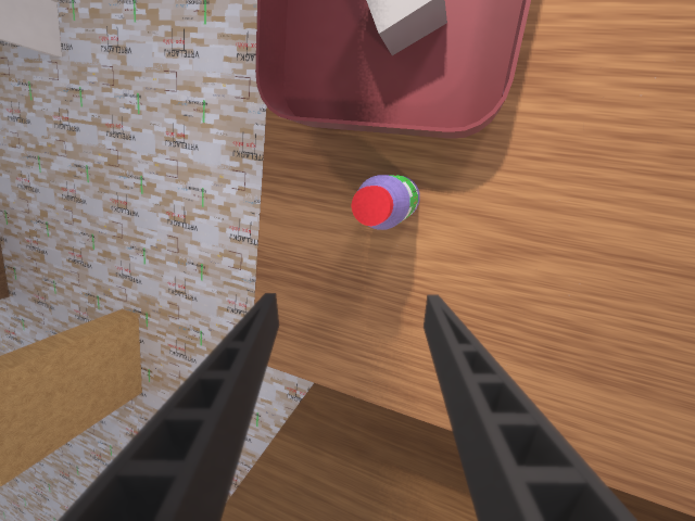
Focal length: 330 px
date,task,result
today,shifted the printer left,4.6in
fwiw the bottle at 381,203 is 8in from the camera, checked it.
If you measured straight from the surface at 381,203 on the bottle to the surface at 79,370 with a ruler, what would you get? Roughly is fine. 56in.
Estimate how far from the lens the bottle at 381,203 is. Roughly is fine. 8in.
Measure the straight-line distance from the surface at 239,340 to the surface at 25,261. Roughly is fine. 80in.
